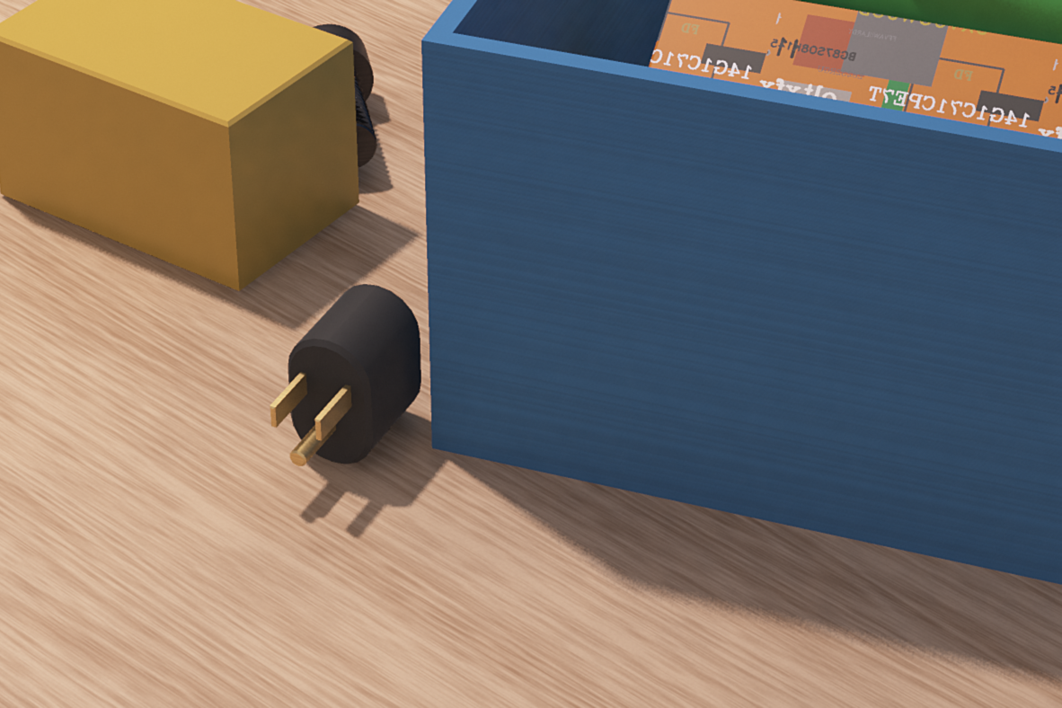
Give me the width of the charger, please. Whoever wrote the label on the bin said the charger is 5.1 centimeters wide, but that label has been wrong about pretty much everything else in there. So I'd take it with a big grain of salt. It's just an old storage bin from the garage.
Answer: 4.3 centimeters
